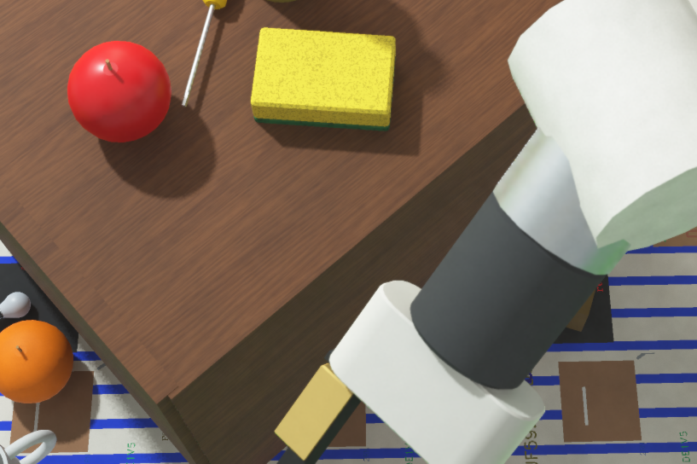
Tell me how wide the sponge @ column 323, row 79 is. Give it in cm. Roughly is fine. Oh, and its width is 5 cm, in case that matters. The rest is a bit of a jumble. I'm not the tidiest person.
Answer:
5 cm
